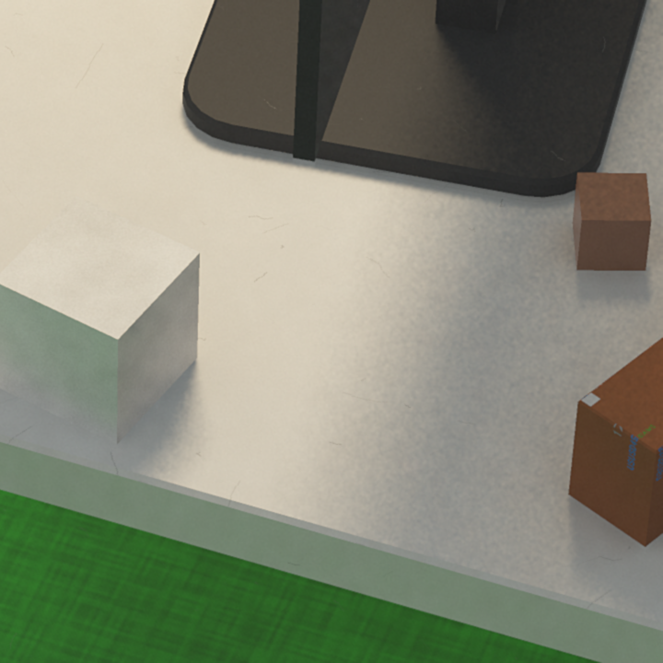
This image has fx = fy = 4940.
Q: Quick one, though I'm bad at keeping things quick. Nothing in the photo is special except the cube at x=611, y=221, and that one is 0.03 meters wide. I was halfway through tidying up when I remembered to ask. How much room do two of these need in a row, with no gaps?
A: 0.06 meters
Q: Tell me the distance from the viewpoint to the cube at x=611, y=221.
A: approx. 1.93 meters
